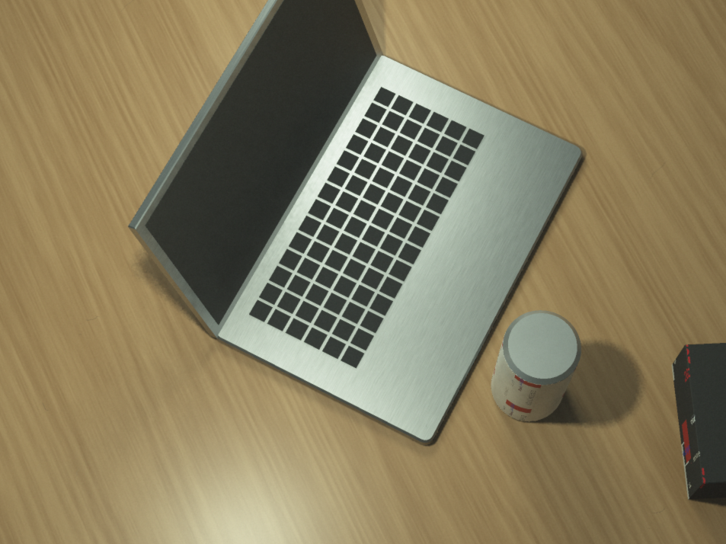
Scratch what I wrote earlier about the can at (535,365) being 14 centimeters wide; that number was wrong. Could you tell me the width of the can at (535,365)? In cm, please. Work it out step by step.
Depth: about 131.9 cm
Endpoints: (499, 353), (570, 377)
Apparent size = sqrt((570 - 499)^2 + (377 - 353)^2) = 75 px
Focal length: about 1580 px
Physical size = depth * apparent size / focal length = 131.9 * 75 / 1580 = 6.3 cm
